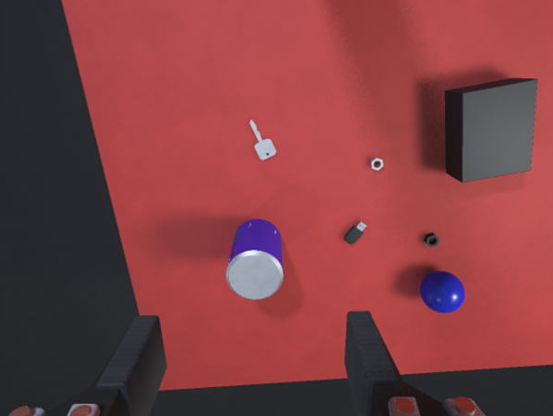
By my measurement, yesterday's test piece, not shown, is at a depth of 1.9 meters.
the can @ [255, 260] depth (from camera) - 0.452 meters
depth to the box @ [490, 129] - 0.455 meters
